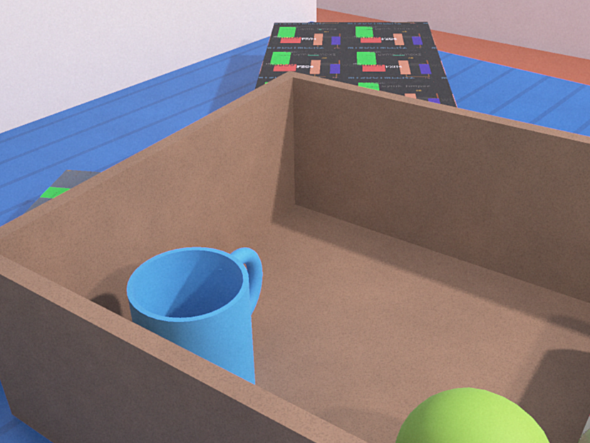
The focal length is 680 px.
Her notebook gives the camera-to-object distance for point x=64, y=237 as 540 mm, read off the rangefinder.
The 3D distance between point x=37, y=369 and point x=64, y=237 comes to 106 mm.
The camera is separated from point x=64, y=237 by 540 mm.
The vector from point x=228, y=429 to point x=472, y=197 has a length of 407 mm.
